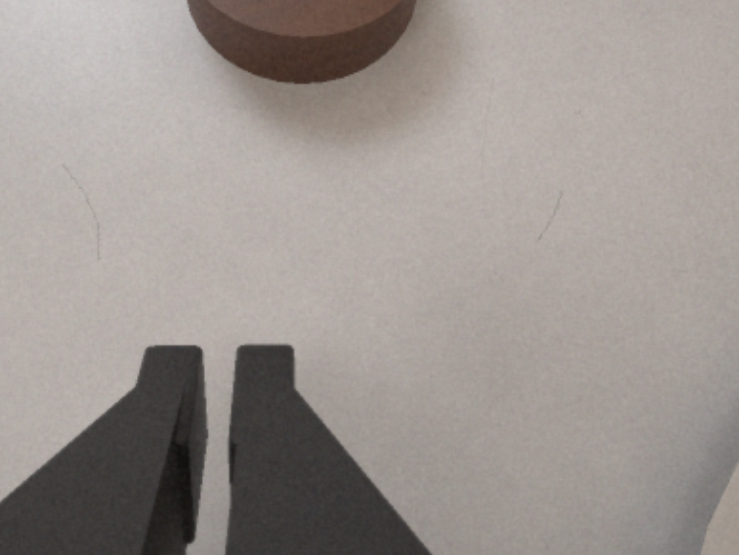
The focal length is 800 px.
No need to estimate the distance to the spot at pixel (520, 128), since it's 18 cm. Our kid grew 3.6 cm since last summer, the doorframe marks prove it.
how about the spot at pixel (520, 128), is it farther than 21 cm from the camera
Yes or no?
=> no
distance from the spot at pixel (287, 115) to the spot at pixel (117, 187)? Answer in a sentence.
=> The straight-line distance between the spot at pixel (287, 115) and the spot at pixel (117, 187) is 4 cm.
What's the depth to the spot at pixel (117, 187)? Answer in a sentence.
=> Seen from the camera, the spot at pixel (117, 187) lies at a depth of 16.7 cm.
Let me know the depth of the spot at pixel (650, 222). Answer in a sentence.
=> In camera coordinates, the spot at pixel (650, 222) has a depth of 17.8 cm.
